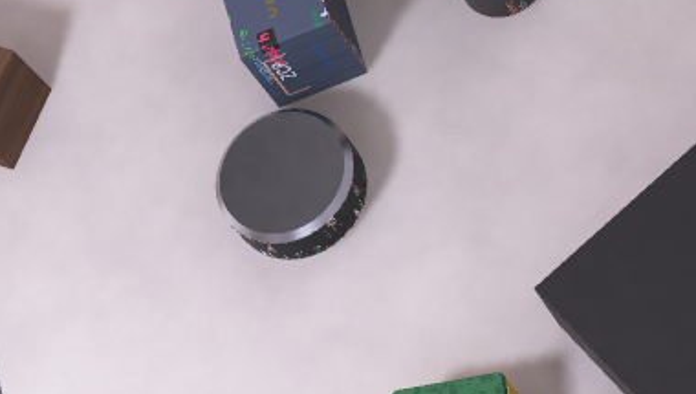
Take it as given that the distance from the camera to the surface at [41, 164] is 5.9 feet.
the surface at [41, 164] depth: 5.9 feet
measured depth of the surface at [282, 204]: 5.5 feet
